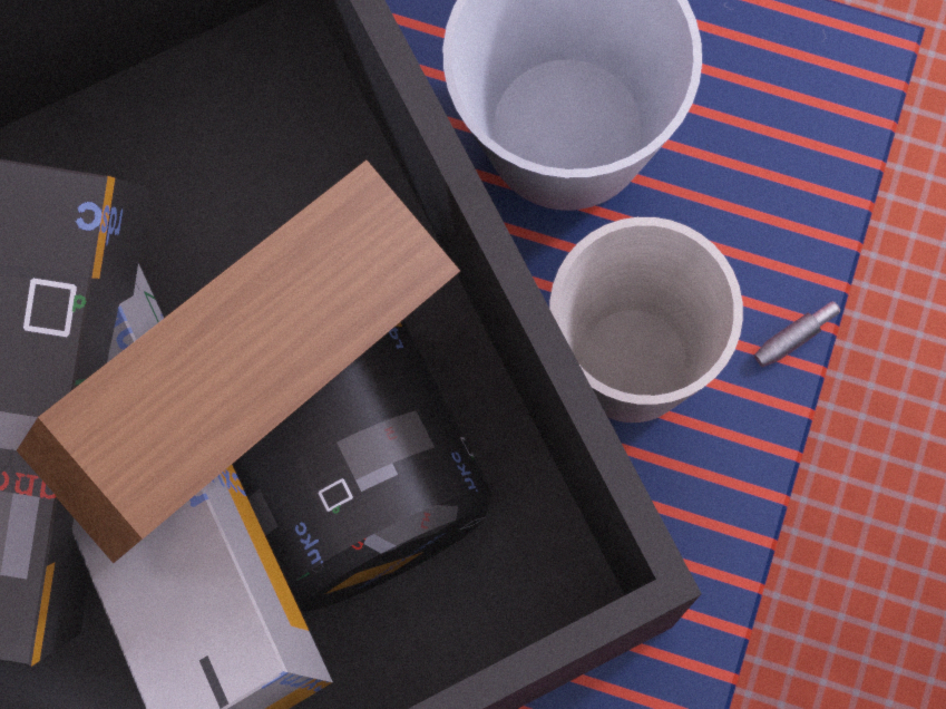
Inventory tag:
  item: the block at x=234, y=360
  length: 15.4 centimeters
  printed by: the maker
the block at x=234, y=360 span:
15.4 centimeters
